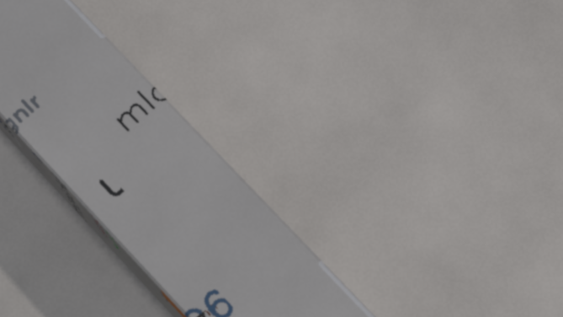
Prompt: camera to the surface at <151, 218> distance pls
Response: Its depth is about 47.6 centimeters.

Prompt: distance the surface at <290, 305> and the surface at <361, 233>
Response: Approximately 6 centimeters.

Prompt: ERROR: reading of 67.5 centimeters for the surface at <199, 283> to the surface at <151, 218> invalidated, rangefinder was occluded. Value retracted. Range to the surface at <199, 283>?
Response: Close to 46.9 centimeters.

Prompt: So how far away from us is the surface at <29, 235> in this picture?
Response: I'd estimate 52.3 centimeters.

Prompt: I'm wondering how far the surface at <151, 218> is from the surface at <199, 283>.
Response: roughly 2.4 centimeters

